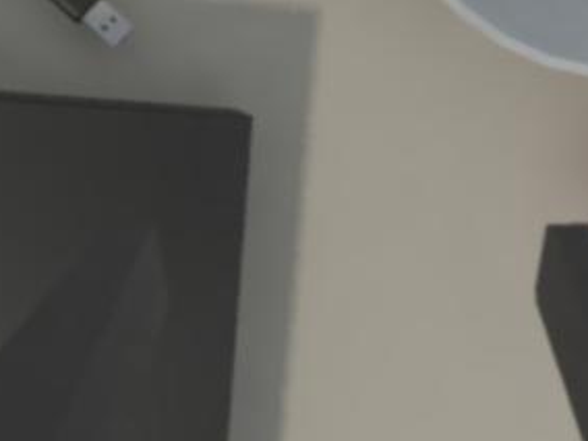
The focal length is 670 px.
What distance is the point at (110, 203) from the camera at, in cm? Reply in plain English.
The depth at the point at (110, 203) is 18.2 cm.
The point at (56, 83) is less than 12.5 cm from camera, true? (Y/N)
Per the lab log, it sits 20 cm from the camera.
N.
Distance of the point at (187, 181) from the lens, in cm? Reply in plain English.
The point at (187, 181) has a depth from the camera of 18.1 cm.
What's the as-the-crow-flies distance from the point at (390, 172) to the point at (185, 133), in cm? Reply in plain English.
The point at (390, 172) and the point at (185, 133) are 8.1 cm apart.
